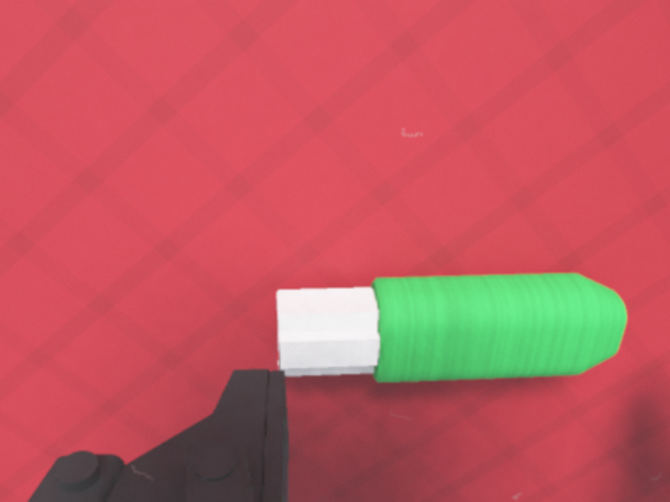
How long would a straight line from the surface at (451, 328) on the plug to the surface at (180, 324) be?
roughly 0.043 m
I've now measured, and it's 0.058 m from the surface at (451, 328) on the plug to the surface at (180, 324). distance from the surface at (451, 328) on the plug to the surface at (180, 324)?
0.058 m
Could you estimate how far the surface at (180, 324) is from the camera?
roughly 0.141 m
